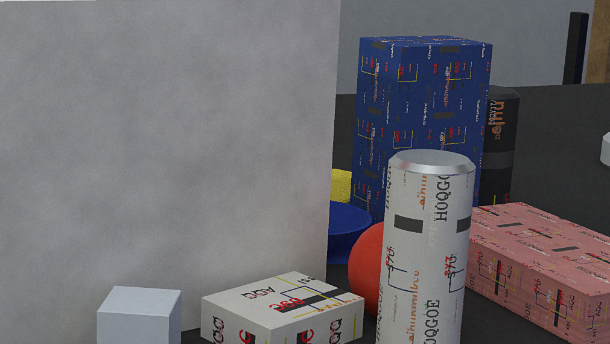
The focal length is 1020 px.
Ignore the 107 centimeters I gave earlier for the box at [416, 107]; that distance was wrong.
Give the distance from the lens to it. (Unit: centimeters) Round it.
85 centimeters
